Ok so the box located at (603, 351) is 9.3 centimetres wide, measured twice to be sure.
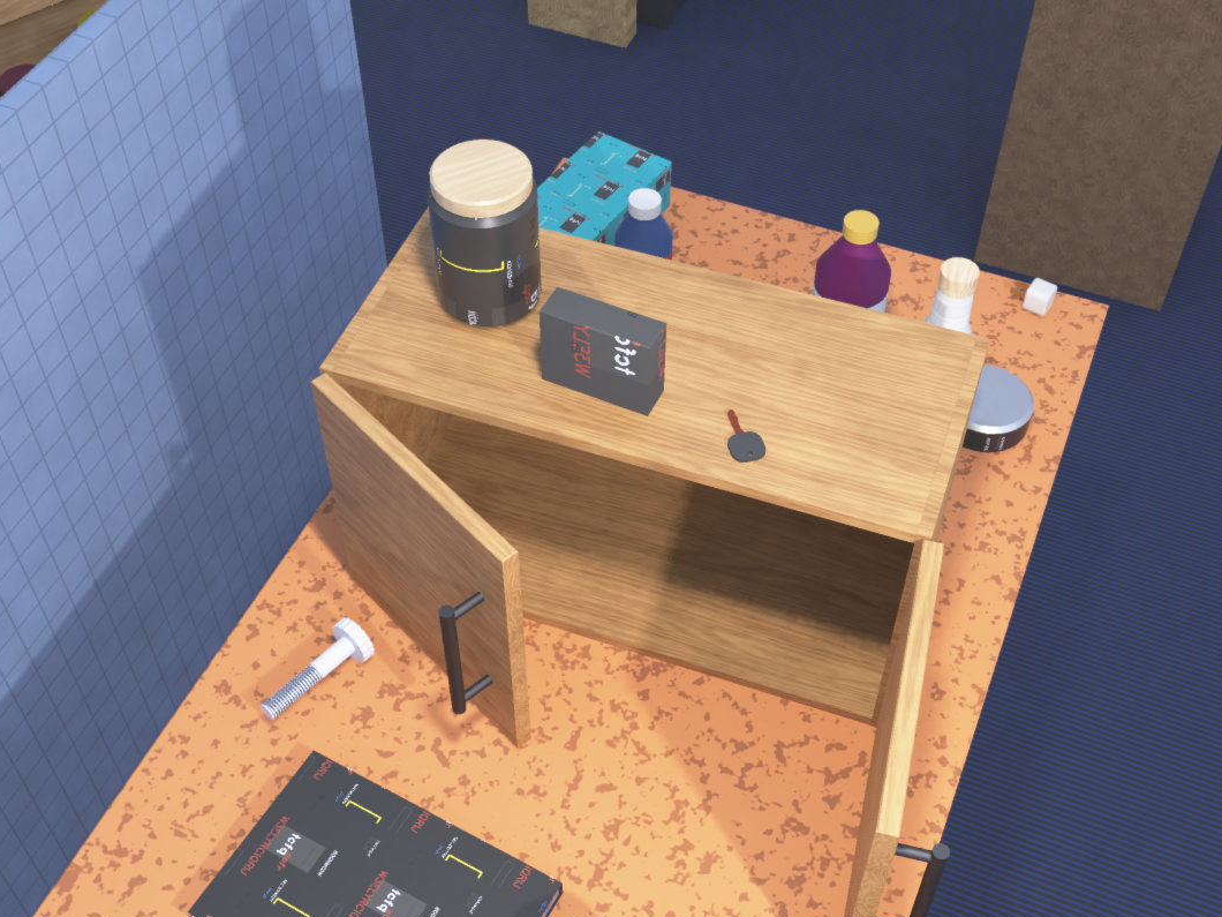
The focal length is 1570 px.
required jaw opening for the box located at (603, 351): 9.3 centimetres.
